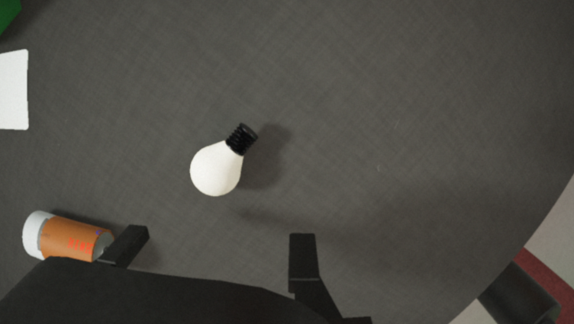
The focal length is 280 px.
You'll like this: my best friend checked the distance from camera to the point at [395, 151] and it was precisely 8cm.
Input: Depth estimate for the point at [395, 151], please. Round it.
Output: 8cm
